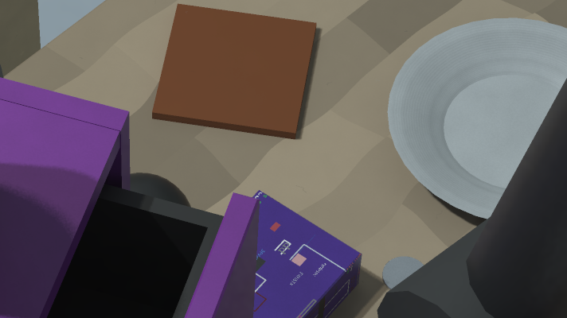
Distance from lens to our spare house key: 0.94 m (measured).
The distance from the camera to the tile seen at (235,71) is 1.39 m.
